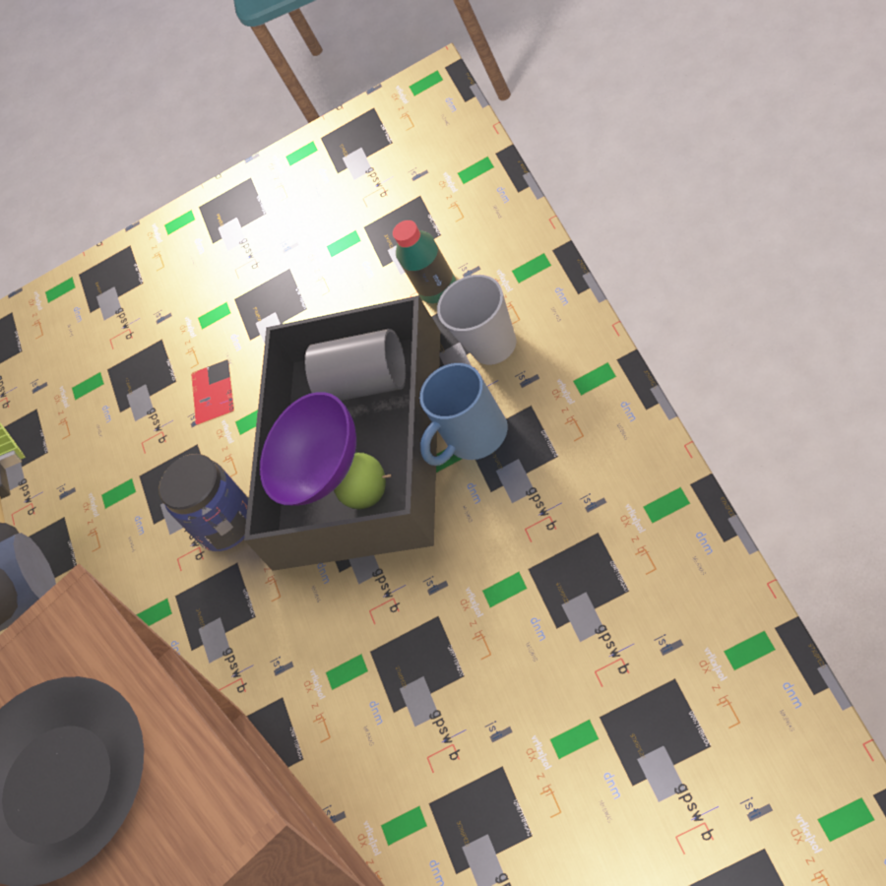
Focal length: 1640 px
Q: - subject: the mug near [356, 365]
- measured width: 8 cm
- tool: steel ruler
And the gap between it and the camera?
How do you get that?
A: True span ≈ 8.0 cm, as given
Edges: (349, 337), (361, 396)
Apparent span = √((361 − 349)² + (396 − 337)²) = 60 px
Depth = focal length × true span / apparent span = 1640 × 8.0 / 60 = 218.7 cm
